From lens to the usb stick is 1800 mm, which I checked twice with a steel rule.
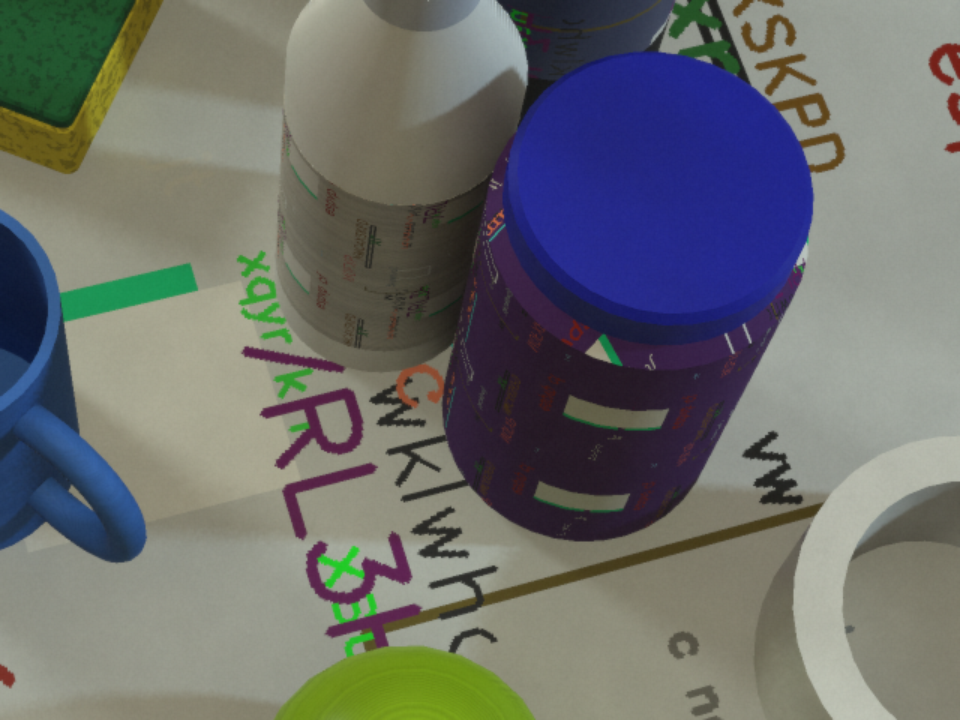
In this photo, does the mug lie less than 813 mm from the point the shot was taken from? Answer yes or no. yes
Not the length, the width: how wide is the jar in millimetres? I'd put it at 76 mm.
